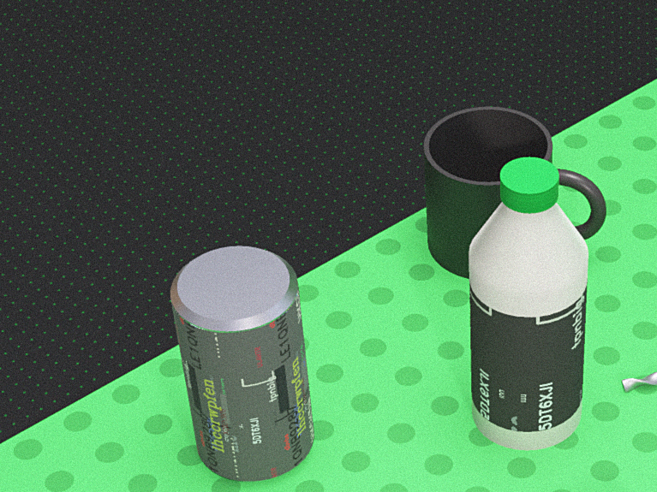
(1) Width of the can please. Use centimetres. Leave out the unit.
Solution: 6.4
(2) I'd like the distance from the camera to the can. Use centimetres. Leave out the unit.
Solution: 93.5
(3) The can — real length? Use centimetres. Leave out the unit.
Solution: 13.2
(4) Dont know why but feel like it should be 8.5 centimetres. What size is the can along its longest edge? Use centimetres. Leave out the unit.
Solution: 13.2
